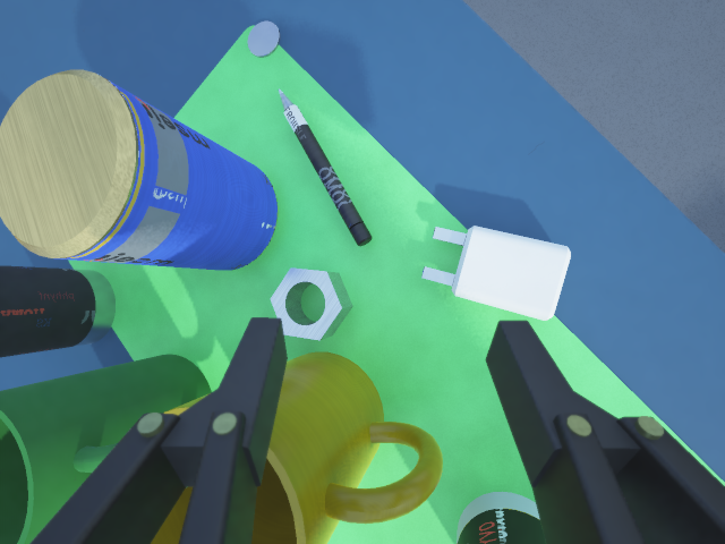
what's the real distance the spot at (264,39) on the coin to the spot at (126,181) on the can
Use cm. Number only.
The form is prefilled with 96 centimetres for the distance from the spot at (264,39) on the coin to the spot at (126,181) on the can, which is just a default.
16.5
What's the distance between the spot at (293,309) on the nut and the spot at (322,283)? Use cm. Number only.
2.8
